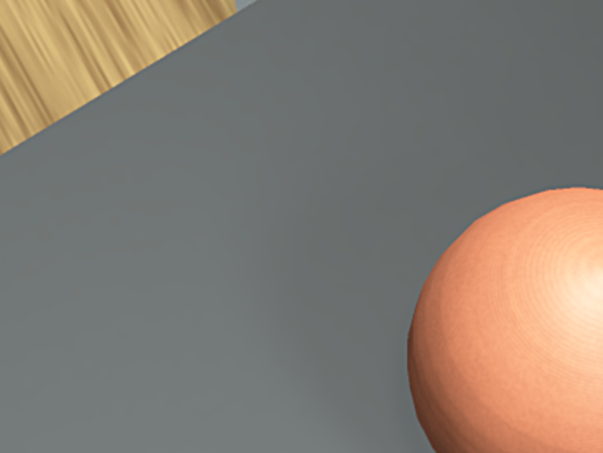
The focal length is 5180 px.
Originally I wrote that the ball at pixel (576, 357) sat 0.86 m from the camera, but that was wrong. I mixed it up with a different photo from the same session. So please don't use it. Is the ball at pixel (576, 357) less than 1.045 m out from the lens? Yes.
